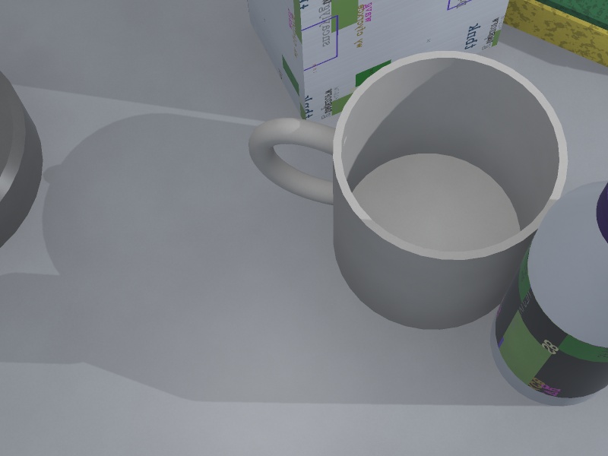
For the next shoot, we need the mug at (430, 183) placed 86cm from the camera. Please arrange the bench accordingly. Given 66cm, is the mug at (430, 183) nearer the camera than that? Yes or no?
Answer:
yes
